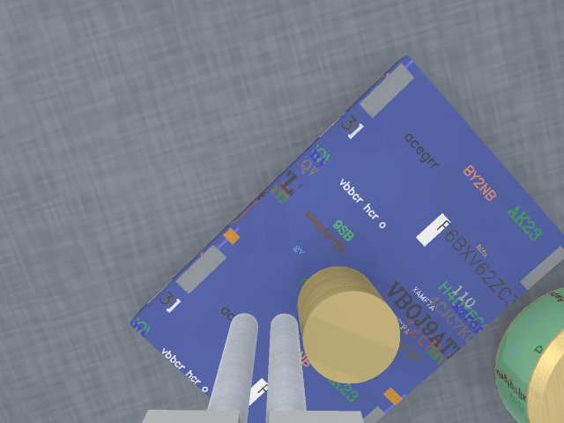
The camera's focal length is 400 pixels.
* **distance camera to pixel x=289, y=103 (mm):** 189
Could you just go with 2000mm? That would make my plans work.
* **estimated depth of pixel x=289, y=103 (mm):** 189
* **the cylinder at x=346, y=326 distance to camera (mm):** 154
